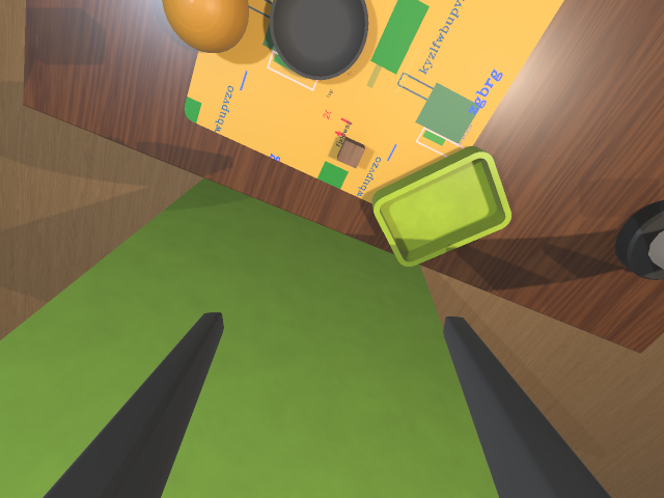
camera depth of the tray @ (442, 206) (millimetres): 397
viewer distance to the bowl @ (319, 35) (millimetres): 328
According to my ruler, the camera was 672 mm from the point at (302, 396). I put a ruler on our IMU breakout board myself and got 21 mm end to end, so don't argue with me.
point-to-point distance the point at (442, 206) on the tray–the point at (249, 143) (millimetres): 233
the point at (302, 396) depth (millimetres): 672
